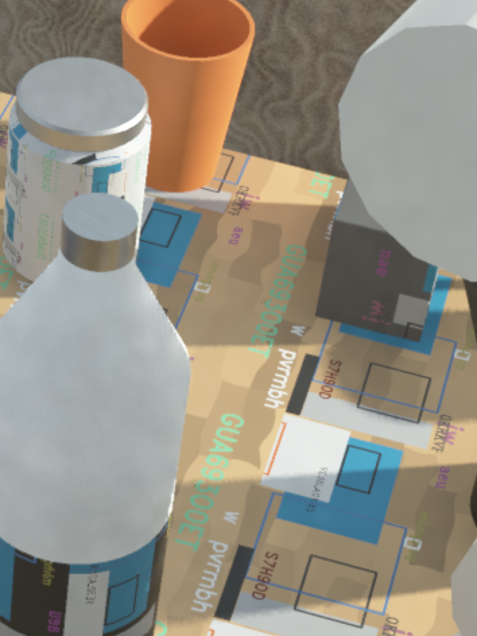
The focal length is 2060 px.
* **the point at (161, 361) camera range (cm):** 84.3
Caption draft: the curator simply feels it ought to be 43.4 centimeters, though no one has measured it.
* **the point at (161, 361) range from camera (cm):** 84.3
